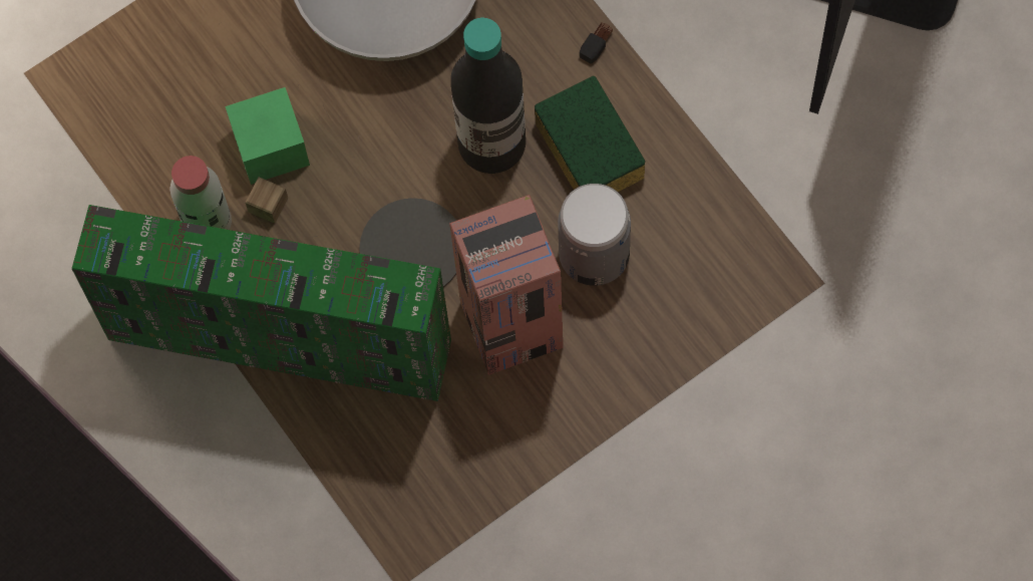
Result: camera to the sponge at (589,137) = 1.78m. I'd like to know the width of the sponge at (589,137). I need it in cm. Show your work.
Depth = 178.0 cm (given)
Edge pixels: (556, 160), (622, 122)
Span in the image = √((622 − 556)² + (160 − 122)²) = 76 px
Focal length ≈ 2850 px
Real span = depth × span in the image / focal length = 178.0 × 76 / 2850 = 4.7 cm
